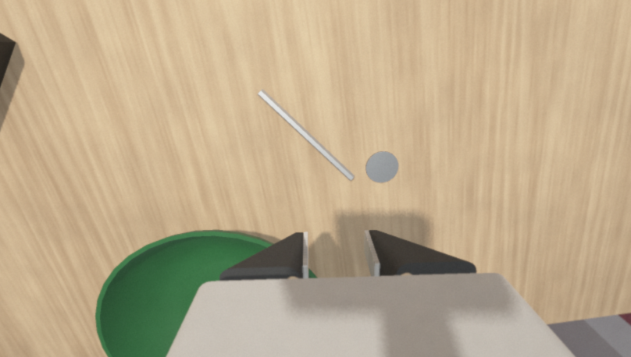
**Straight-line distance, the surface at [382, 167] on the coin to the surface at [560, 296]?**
approximately 7.9 inches

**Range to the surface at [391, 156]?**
approximately 8.8 inches

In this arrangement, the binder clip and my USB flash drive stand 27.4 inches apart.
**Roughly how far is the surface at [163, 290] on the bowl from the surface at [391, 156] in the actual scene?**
approximately 7.8 inches

